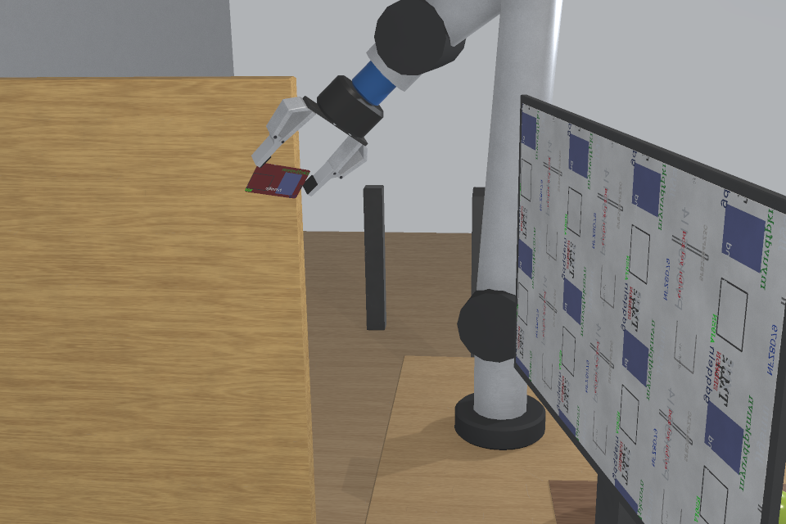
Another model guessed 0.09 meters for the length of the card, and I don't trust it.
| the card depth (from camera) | 1.38 meters |
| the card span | 0.08 meters |
